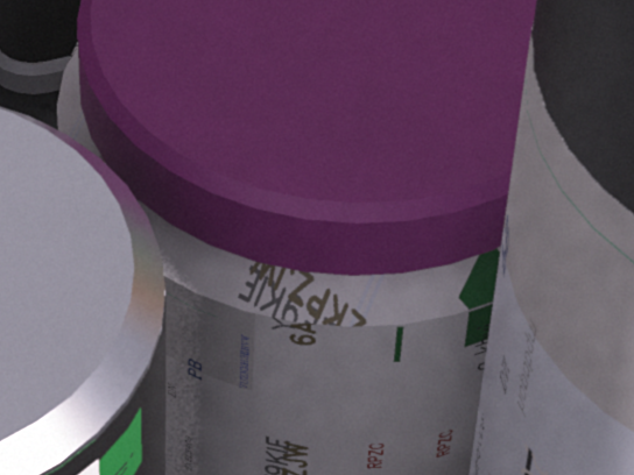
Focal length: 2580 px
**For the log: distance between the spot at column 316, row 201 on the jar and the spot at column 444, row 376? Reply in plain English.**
~39 millimeters

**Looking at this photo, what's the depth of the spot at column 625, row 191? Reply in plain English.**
286 millimeters from the camera.

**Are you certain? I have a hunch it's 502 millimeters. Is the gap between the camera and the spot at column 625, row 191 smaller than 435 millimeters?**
Yes

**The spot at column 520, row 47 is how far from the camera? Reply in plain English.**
About 384 millimeters from the camera.

